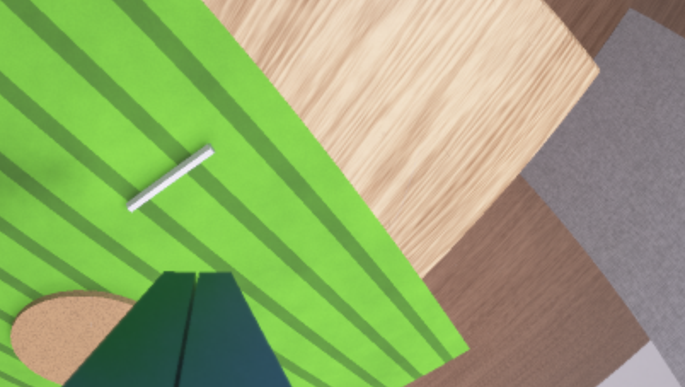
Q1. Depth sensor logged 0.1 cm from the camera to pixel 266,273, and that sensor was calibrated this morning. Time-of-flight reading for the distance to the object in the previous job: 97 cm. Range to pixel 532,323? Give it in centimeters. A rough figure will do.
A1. Around 240 cm

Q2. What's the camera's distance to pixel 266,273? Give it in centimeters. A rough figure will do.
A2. Roughly 24 cm. The 0.1 cm figure must have the wrong number or unit.

